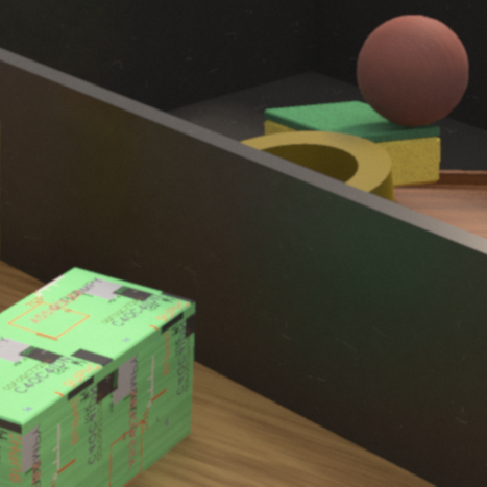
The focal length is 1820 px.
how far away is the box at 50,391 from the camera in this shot It's 0.747m away.
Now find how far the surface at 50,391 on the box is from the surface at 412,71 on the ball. Estimated: 0.387m.
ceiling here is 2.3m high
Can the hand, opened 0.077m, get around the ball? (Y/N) Y
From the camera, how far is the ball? It's roughly 1.063m from the lens.
